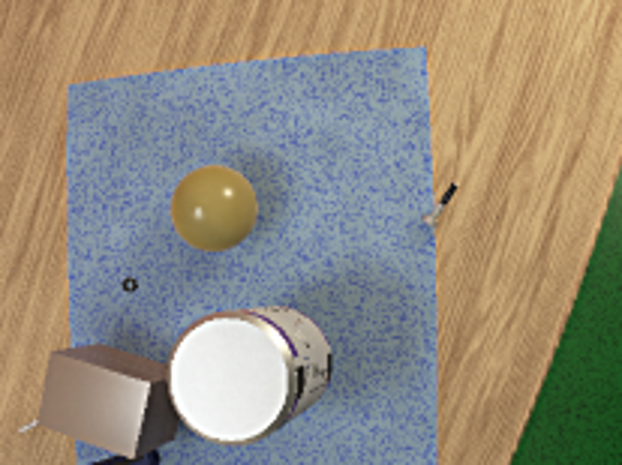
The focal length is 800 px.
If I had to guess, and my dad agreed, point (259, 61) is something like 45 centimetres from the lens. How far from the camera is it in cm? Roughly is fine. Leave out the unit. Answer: 54
